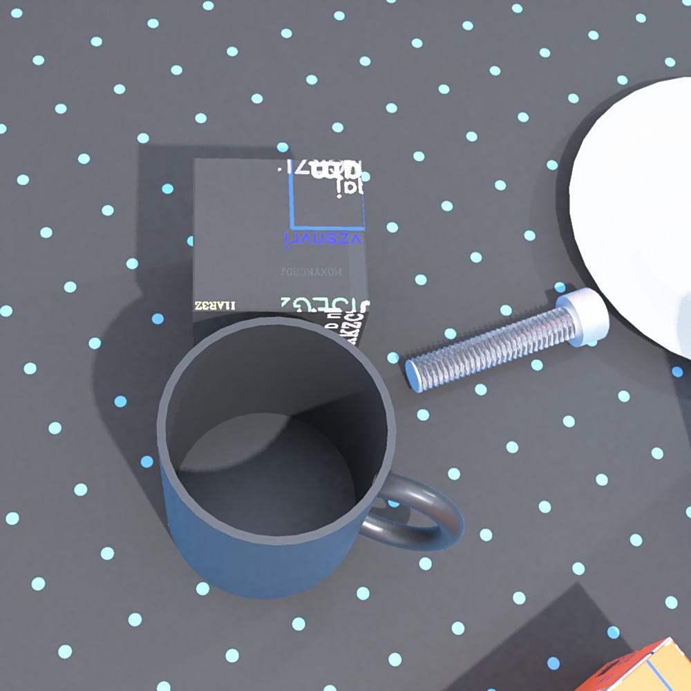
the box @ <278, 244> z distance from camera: 0.456 m
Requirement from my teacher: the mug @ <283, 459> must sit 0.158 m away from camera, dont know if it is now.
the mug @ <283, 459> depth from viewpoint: 0.515 m
